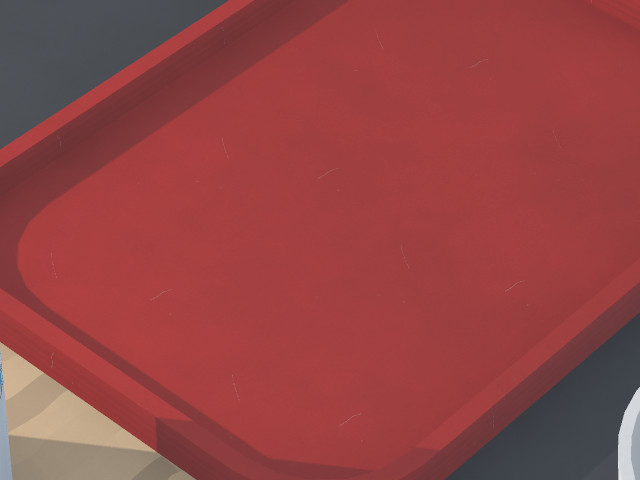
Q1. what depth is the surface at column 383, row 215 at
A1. approximately 812 mm

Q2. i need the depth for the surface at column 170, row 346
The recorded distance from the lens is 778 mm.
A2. 778 mm

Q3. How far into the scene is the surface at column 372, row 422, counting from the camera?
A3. approximately 757 mm

